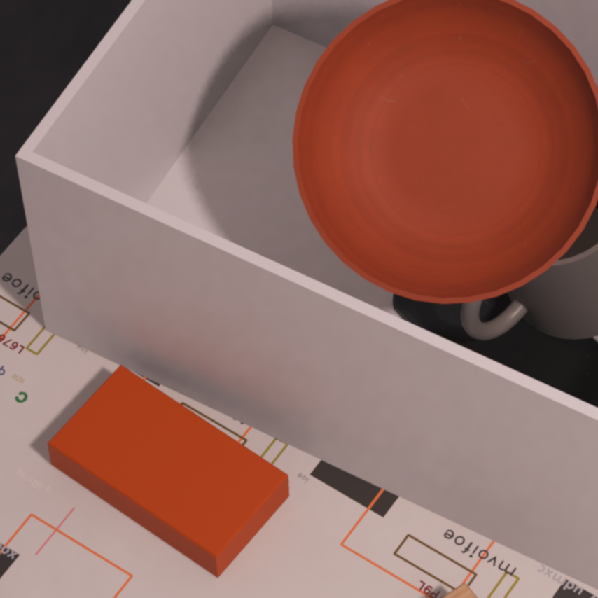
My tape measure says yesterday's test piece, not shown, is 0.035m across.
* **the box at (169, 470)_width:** 0.07m
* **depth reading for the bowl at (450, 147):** 1.55m
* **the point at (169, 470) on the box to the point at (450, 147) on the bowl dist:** 0.23m
